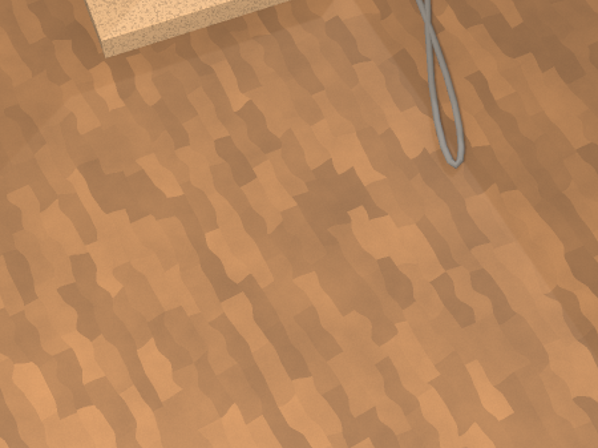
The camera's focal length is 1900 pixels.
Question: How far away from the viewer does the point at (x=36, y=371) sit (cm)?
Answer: 107.3

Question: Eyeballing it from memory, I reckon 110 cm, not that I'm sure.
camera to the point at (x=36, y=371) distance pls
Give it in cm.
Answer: 107.3

